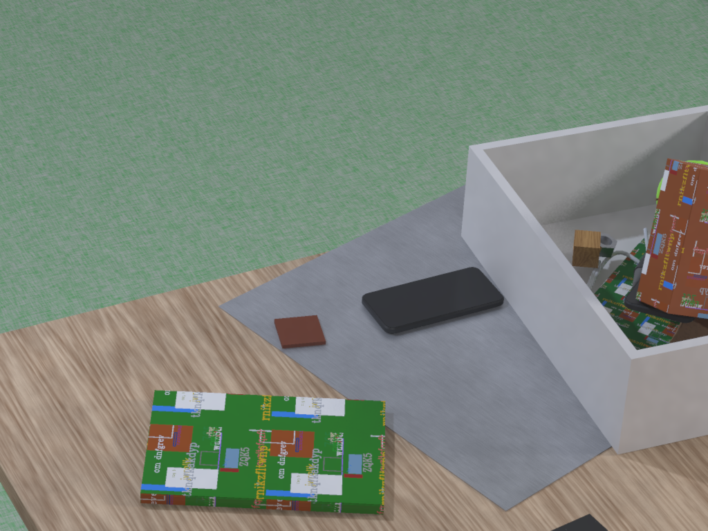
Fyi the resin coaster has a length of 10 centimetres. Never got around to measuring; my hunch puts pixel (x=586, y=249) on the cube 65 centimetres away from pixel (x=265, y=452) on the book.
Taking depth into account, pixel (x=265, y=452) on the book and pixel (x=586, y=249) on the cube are 47 centimetres apart.
